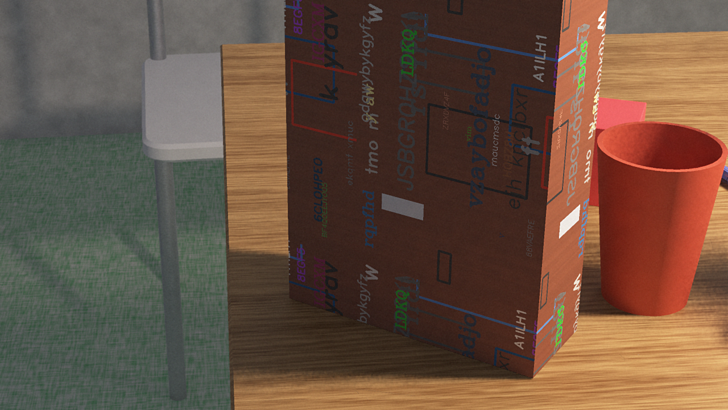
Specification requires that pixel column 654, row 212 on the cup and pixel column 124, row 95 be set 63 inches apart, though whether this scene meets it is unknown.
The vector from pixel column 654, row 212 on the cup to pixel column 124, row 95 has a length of 99.6 inches.
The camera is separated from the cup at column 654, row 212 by 28 inches.
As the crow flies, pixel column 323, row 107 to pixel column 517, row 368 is 6.9 inches.
